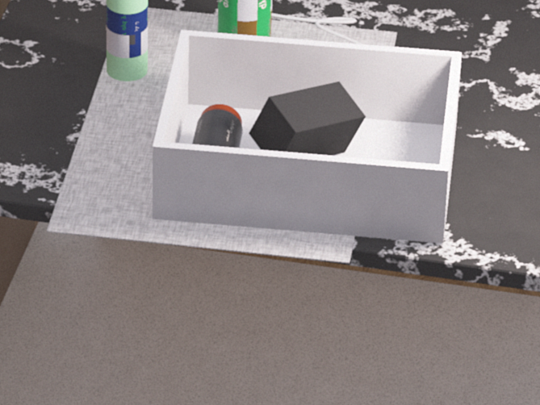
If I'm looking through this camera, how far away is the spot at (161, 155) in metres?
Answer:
It's 4.31 meters away.
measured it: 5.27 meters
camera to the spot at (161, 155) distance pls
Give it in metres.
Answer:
That's given as 5.27 meters.
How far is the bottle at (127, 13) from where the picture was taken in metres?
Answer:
It's 5.61 meters away.
